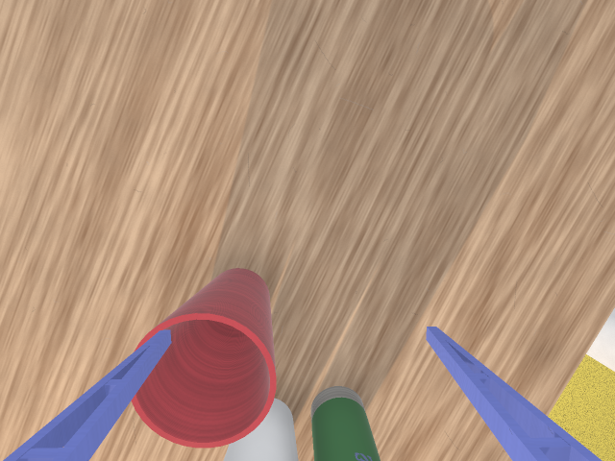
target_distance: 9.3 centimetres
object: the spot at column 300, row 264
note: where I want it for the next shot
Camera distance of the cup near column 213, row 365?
22.3 centimetres

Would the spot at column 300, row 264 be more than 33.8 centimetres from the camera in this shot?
No

